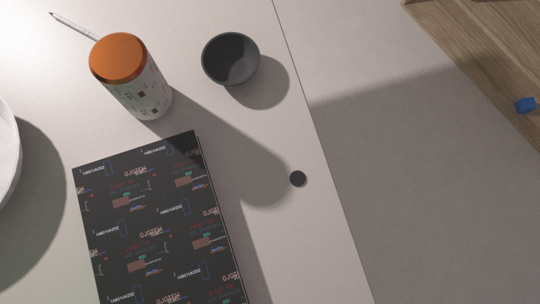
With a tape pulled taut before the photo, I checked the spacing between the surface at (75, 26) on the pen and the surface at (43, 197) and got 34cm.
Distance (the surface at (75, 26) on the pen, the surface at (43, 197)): 34cm
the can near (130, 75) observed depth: 57cm
